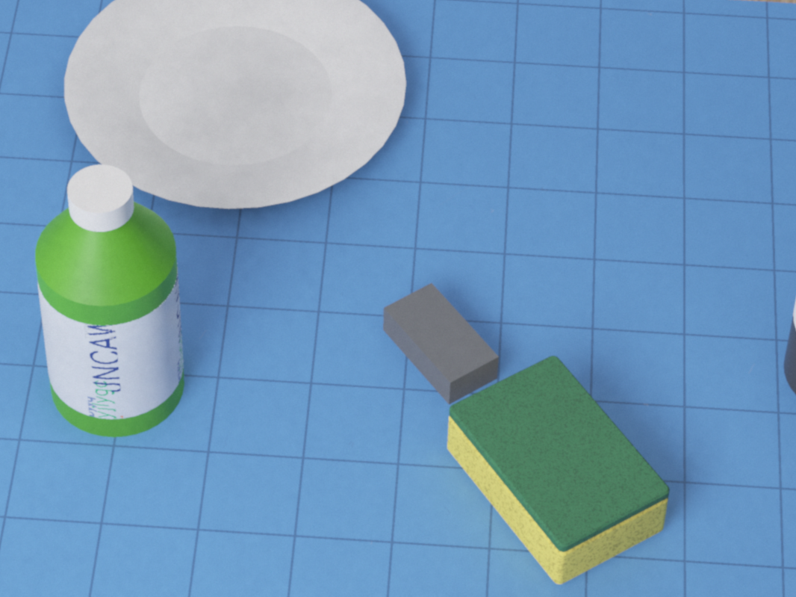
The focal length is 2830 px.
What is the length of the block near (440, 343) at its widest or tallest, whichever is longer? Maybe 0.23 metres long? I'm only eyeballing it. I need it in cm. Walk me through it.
Distance from the camera ~ 142.2 cm
Edges: (401, 298), (479, 387)
Size in the image = sqrt((479 - 401)**2 + (387 - 298)**2) = 118 px
Physical size = distance from the camera * size in the image / focal length = 142.2 * 118 / 2830 = 5.9 cm
